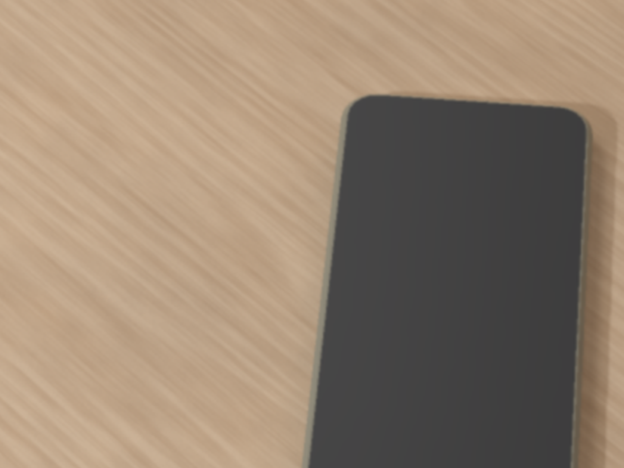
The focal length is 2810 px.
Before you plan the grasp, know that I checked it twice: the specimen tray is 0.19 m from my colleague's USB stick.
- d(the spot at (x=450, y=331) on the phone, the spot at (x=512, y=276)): 0.026 m.
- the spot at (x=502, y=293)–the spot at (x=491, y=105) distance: 0.069 m.
